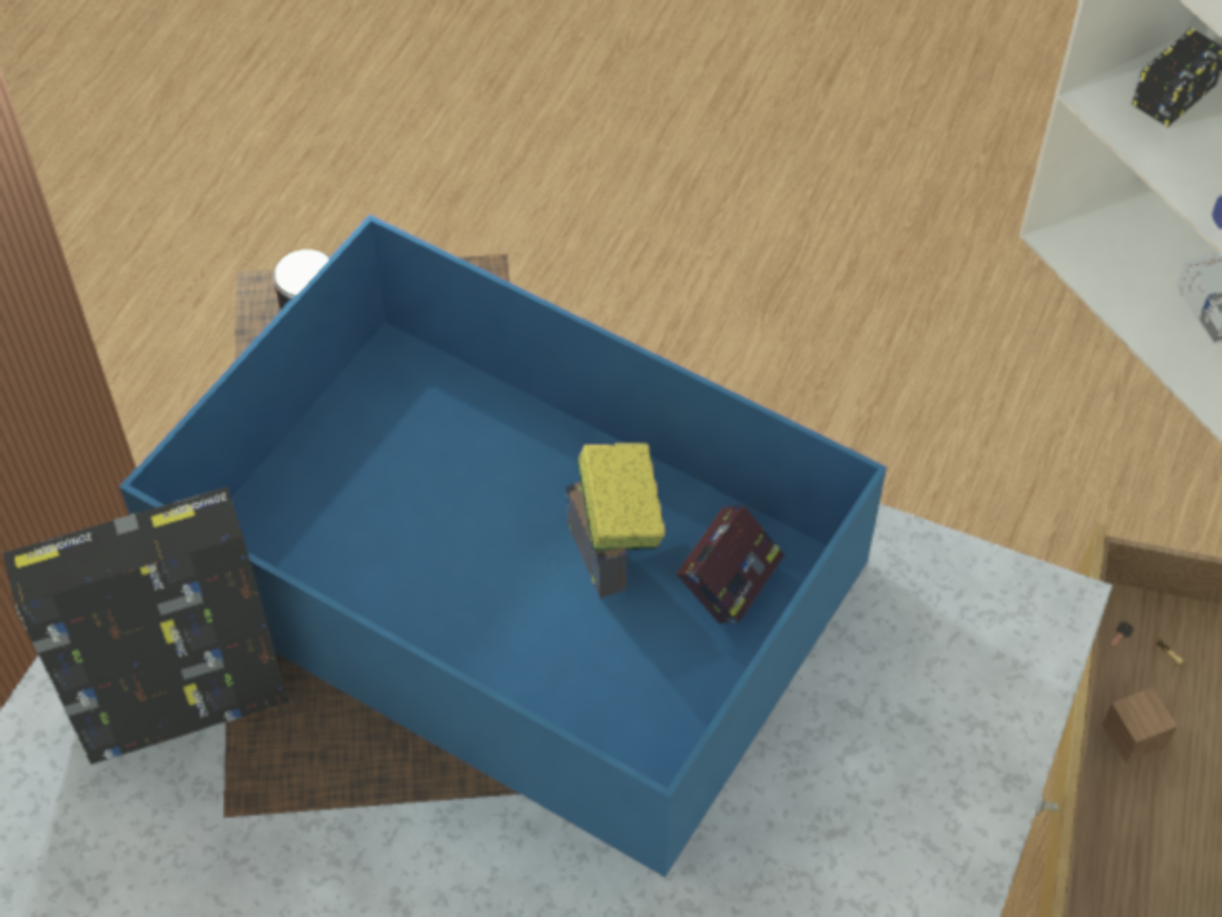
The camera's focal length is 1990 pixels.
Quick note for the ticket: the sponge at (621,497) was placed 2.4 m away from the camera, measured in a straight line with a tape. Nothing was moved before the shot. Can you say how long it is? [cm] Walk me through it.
Distance from the camera = 240.0 cm (given)
Edge pixels: (611, 445), (629, 548)
Apparent span = √((629 − 611)² + (548 − 445)²) = 105 px
True span = distance from the camera × apparent span / focal length = 240.0 × 105 / 1990 = 12.7 cm
